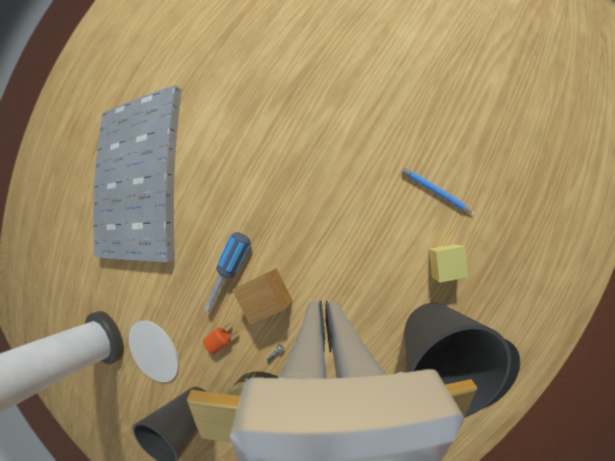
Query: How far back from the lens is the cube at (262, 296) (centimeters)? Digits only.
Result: 25.9
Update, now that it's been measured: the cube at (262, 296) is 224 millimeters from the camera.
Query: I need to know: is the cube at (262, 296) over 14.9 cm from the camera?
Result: Yes.
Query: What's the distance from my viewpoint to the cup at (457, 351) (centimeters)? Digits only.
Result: 20.1
